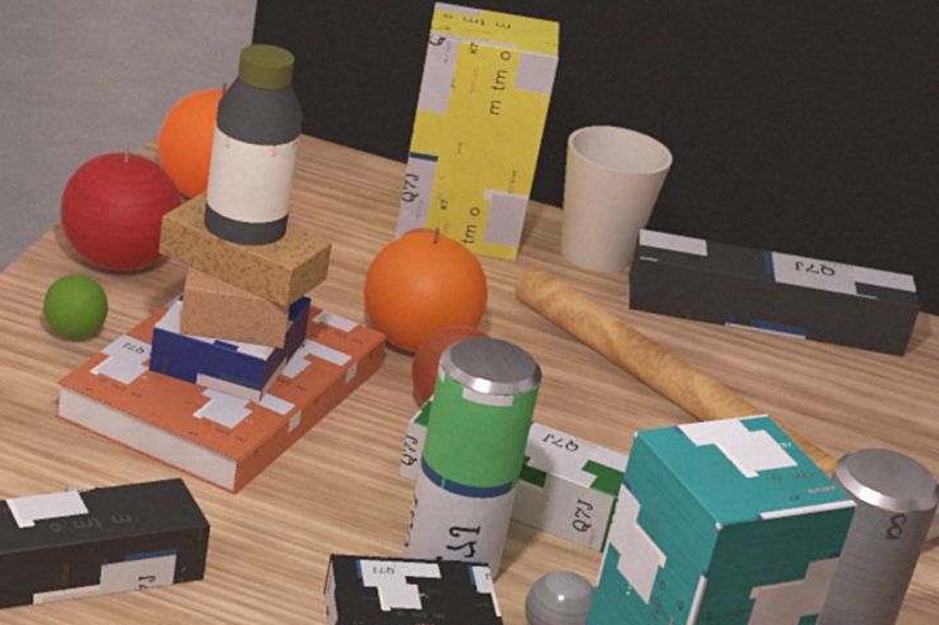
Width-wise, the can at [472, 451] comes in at 5.1 centimeters.
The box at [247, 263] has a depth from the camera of 124.8 centimeters.
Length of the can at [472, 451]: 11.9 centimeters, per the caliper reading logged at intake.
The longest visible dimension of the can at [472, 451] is 11.9 centimeters.
